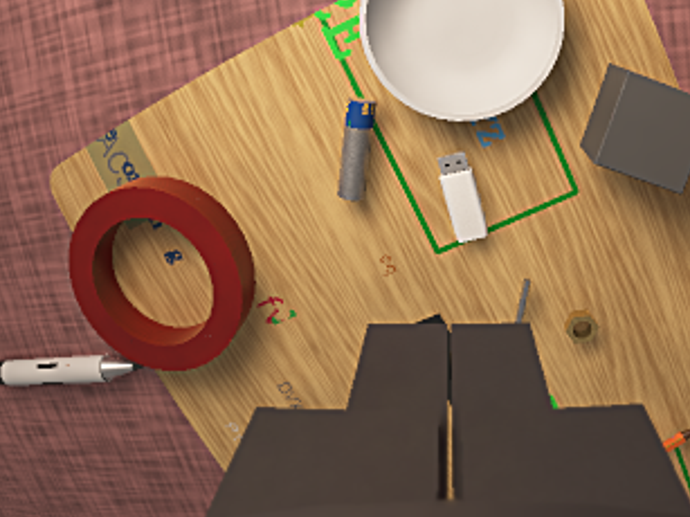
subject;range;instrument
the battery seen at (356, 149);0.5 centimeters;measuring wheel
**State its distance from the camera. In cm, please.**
Roughly 32.3 centimeters. The 0.5 centimeters figure must have the wrong number or unit.

